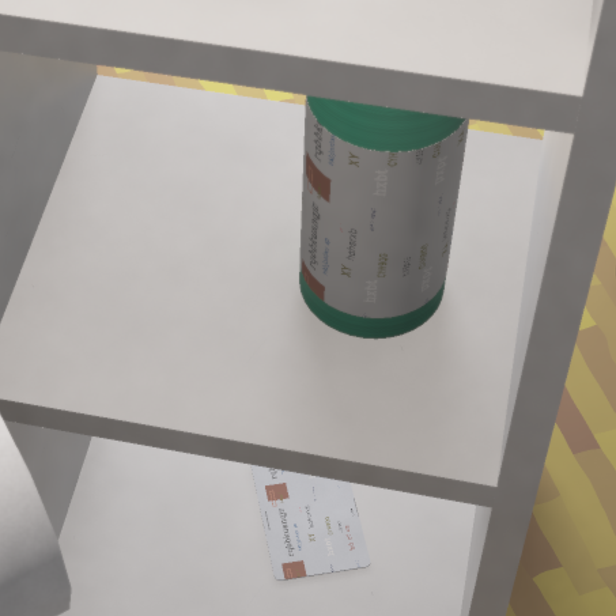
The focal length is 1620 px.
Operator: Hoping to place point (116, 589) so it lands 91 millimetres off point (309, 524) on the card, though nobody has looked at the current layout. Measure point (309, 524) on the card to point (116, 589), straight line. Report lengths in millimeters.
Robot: It's about 114 millimetres.
